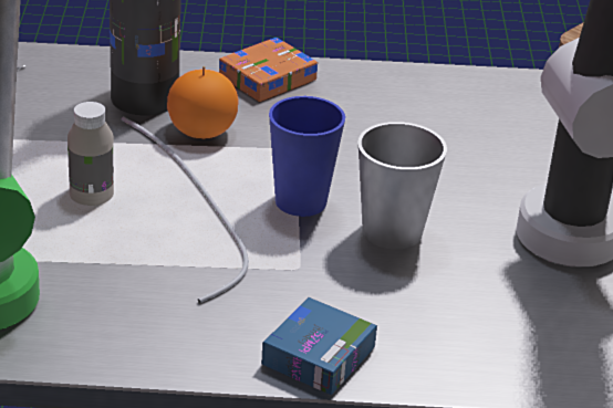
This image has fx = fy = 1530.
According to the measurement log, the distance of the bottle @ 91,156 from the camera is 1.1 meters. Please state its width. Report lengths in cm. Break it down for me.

Distance ≈ 110.0 cm (your figure)
Edges: (68, 153), (113, 153)
Size in the image = 113 - 68 = 45 px
Real size = distance · size in the image / focal length = 110.0 · 45 / 1530 = 3.2 cm
